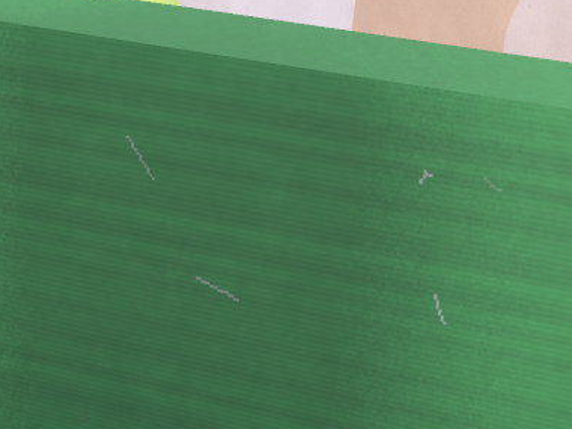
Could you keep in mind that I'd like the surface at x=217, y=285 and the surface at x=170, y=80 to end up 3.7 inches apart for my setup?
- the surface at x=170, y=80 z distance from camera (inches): 5.5
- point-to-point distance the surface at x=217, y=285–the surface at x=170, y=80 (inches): 0.7
